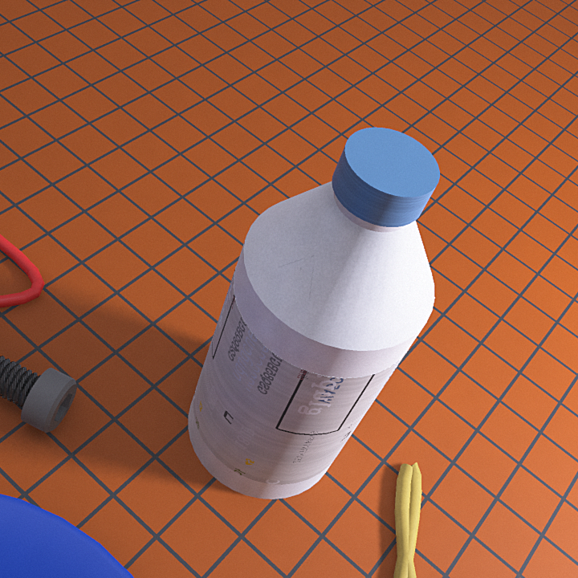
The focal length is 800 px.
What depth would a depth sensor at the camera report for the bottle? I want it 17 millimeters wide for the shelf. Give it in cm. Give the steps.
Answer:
Real size: about 6.5 cm
Edge pixels: (238, 259), (398, 364)
Apparent size = sqrt((398 - 238)^2 + (364 - 259)^2) = 191 px
Depth = focal length * real size / apparent size = 800 * 6.5 / 191 = 27.2 cm
